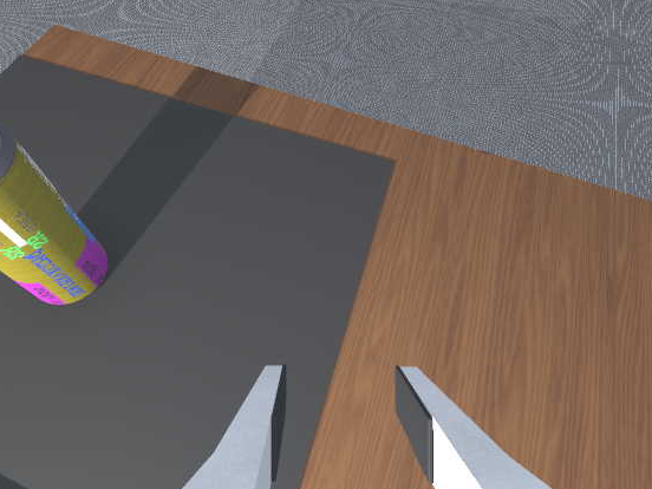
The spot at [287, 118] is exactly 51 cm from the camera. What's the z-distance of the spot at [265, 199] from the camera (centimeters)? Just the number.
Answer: 45.2
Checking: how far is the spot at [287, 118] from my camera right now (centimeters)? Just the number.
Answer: 51
